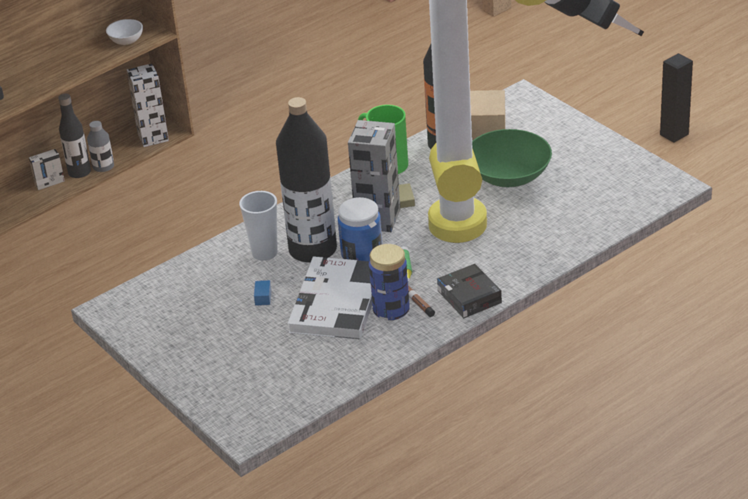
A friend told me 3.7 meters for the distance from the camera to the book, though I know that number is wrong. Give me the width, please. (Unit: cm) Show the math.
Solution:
Distance from the camera ≈ 300.0 cm
Edge pixels: (298, 294), (372, 301)
Span in pixels = √((372 - 298)² + (301 - 294)²) = 74 px
Focal length ≈ 1760 px
Actual span = distance from the camera × span in pixels / focal length = 300.0 × 74 / 1760 = 12.6 cm
